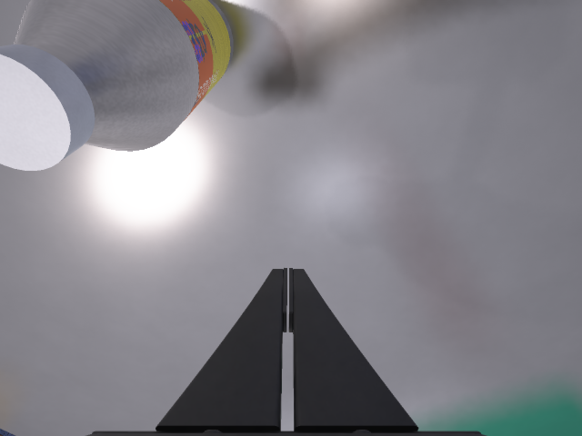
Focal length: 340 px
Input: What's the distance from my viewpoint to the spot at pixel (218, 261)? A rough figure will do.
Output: That's 35 centimeters.
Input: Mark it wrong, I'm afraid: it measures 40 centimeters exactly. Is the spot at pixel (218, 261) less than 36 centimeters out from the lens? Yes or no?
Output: No
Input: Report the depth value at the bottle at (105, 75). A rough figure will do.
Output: That's 12 centimeters.
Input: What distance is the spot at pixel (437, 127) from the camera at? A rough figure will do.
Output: That's 31 centimeters.
